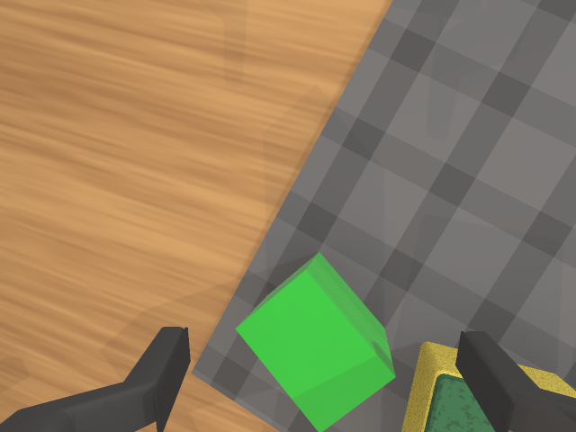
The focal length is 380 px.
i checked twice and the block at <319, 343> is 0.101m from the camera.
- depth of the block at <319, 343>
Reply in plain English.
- The block at <319, 343> has a depth from the camera of 0.101m.
